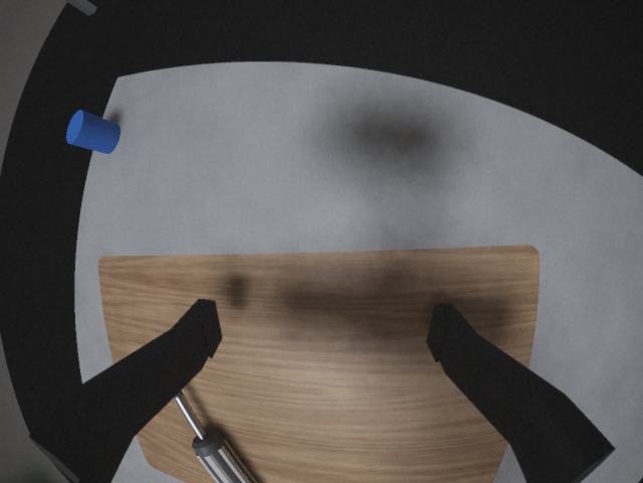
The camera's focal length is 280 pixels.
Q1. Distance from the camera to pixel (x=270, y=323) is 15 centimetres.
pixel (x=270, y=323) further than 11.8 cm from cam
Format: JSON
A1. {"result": true}

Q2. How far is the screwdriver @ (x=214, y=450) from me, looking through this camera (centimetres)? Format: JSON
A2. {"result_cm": 14}

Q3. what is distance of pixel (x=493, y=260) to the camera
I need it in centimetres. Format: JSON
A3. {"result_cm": 12.6}

